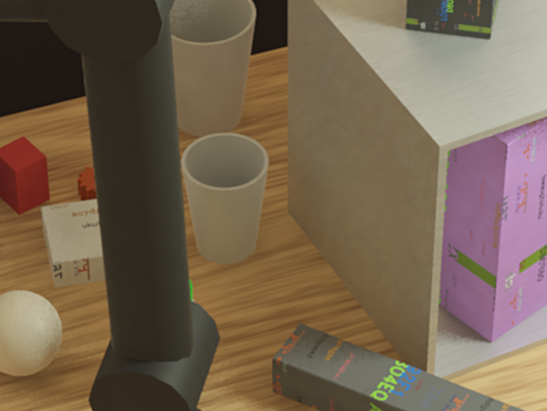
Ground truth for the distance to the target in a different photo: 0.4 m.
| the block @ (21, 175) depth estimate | 2.1 m. |
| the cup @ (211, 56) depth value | 2.2 m. |
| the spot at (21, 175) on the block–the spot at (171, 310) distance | 0.4 m. |
